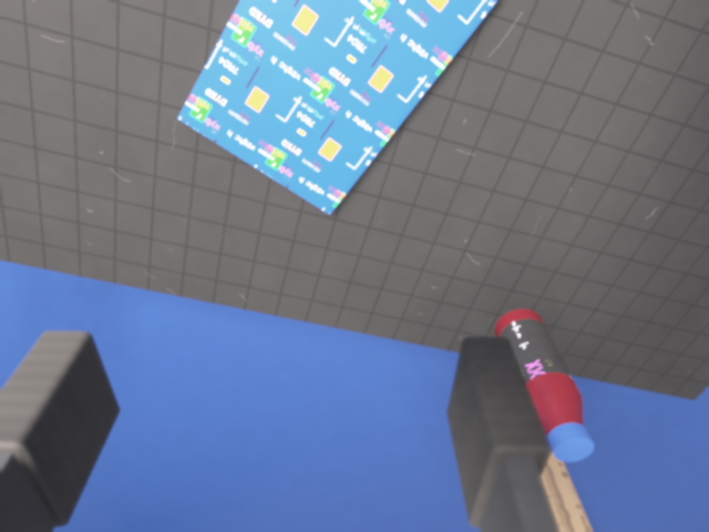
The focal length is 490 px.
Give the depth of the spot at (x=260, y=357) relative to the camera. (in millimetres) 1388
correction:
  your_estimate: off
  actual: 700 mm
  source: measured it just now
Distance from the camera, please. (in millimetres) 700
